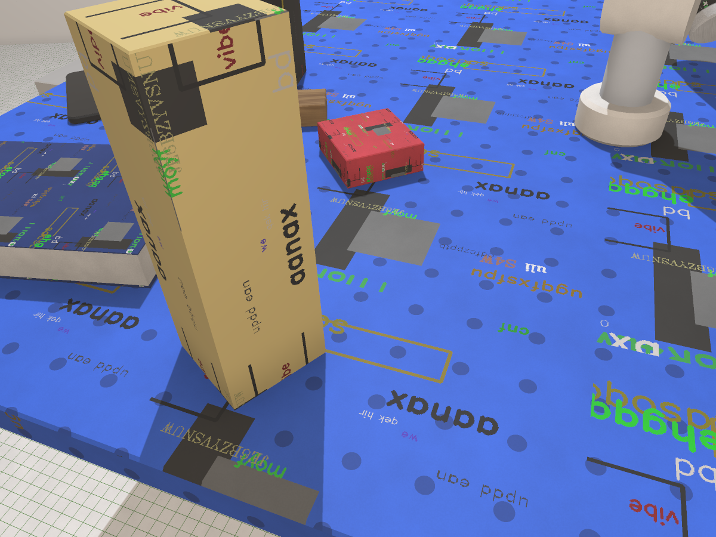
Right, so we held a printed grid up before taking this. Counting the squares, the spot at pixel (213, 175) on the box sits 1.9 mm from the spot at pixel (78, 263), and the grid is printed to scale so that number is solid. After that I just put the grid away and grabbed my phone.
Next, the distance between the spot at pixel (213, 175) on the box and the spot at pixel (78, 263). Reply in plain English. About 222 mm, going by the photo. Is 1.9 mm a typo?
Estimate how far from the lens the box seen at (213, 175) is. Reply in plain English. The camera is 239 mm from the box seen at (213, 175).
